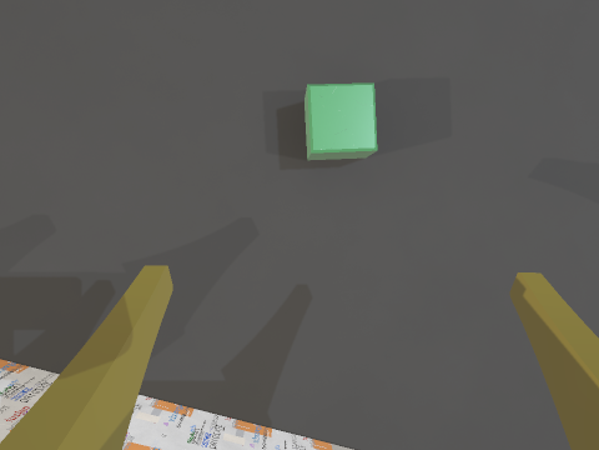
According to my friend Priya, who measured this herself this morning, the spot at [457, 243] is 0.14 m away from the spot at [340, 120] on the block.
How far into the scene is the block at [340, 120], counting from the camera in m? 0.28 m.
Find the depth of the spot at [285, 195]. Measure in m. 0.32 m.
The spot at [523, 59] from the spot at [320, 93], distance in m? 0.18 m.
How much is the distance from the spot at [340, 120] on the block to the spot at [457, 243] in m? 0.14 m.
